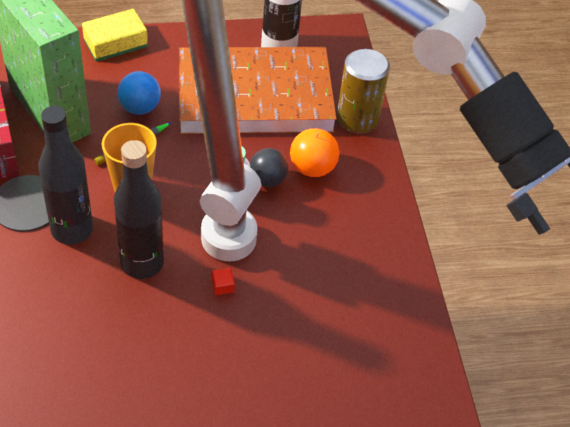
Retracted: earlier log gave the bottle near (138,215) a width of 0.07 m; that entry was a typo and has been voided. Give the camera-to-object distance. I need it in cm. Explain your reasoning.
Physical size ~ 5.9 cm
Opposite edges: (114, 211), (161, 208)
Size in the image = sqrt((161 - 114)**2 + (211 - 208)**2) = 47 px
Focal length ~ 970 px
Depth = focal length * physical size / size in the image = 970 * 5.9 / 47 = 121.8 cm
